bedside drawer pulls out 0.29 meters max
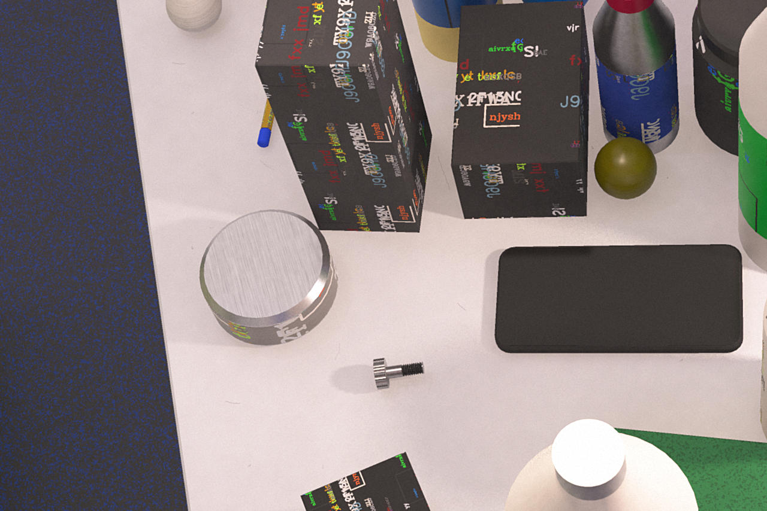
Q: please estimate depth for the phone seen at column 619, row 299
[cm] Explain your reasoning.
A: Physical size ≈ 15.1 cm
Endpoints: (496, 299), (742, 298)
Apparent size = √((742 - 496)² + (299 - 298)²) = 246 px
Focal length ≈ 1810 px
Distance = focal length × physical size / apparent size = 1810 × 15.1 / 246 = 111.1 cm
